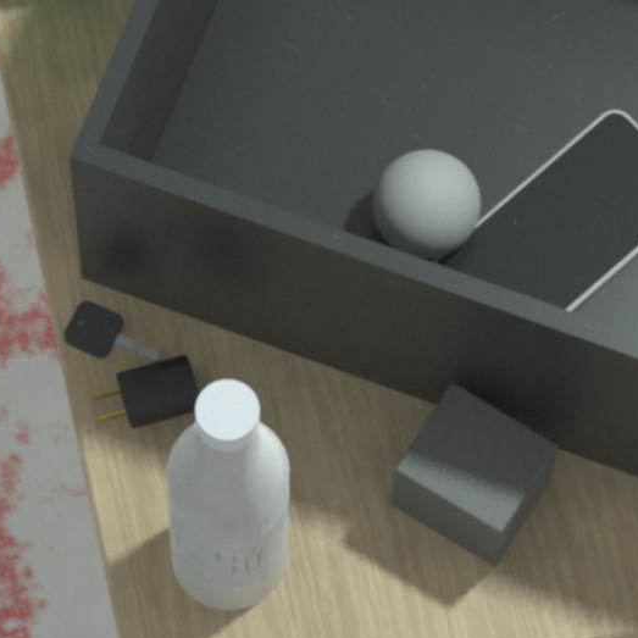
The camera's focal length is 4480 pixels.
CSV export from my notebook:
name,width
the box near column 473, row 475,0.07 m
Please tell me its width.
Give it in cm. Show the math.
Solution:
Real size = 7.0 cm (as stated)
No estimate is needed, so the answer is 7.0 cm.
